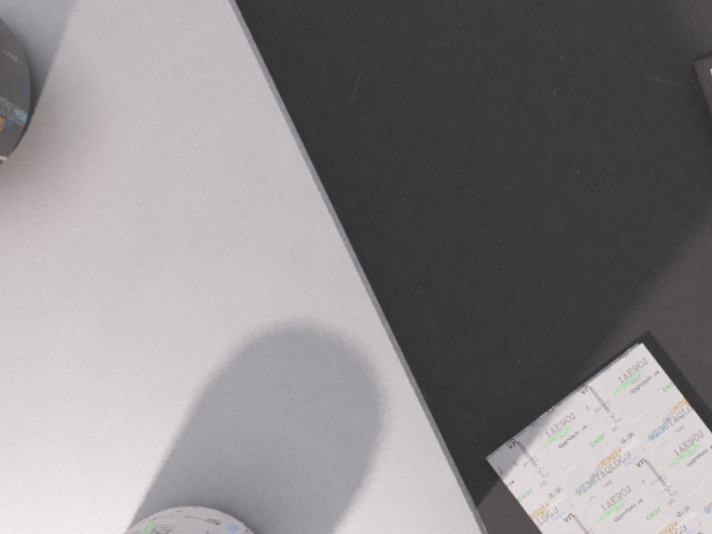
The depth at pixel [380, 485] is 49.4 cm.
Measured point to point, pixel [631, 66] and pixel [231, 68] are 46 cm apart.
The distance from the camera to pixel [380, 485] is 49.4 cm.
